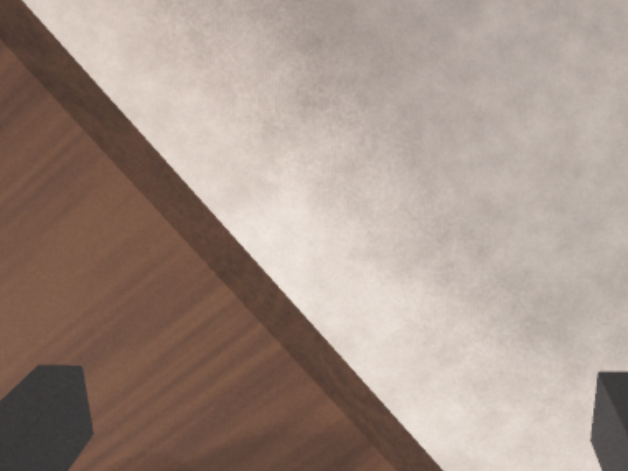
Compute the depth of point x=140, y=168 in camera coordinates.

about 256 mm

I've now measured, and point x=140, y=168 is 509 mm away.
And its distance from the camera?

509 mm

